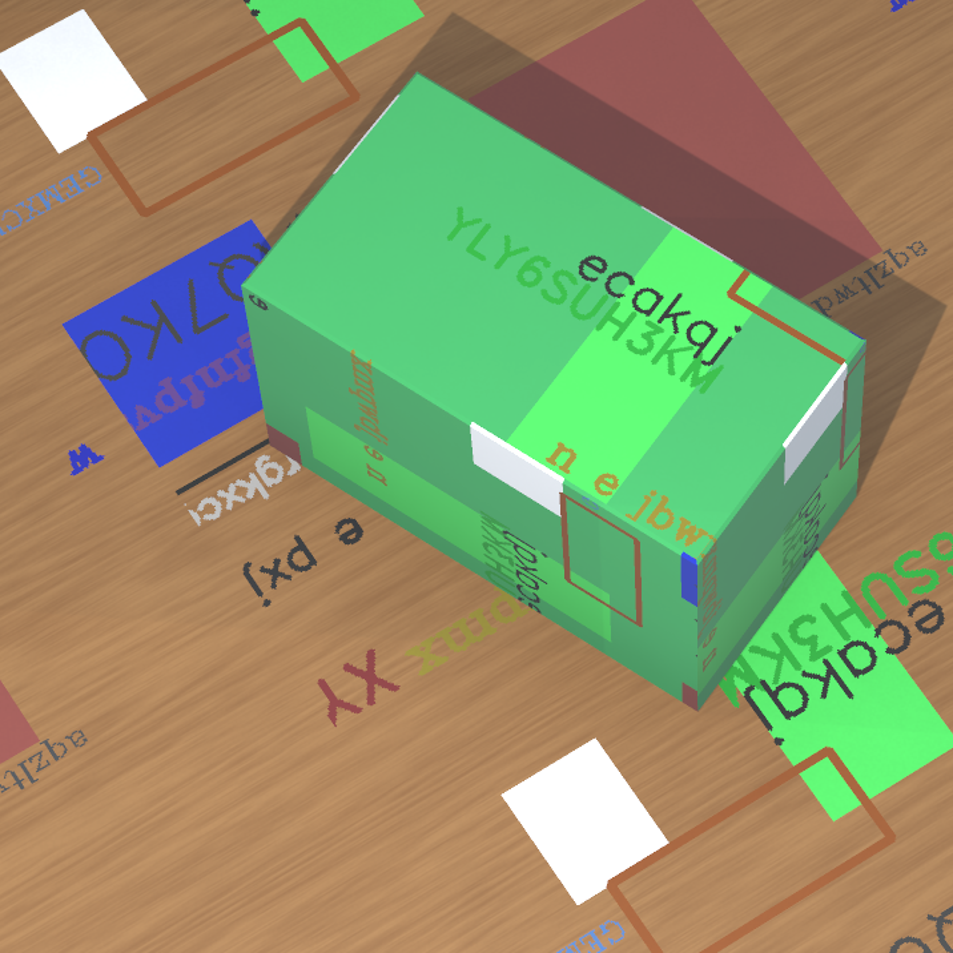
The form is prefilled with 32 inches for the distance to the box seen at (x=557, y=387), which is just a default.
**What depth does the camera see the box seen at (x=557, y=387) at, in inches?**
Looks like 40.9 inches.

